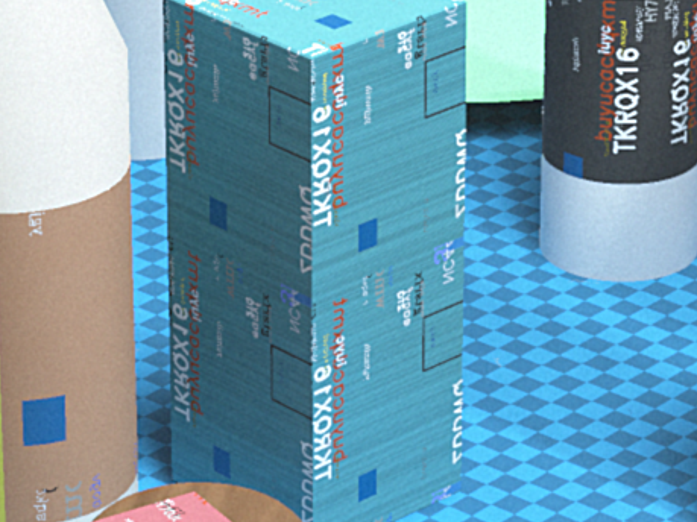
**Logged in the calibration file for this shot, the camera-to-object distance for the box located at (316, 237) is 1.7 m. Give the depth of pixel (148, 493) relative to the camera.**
1.52 m

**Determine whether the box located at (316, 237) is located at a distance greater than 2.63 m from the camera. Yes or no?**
No

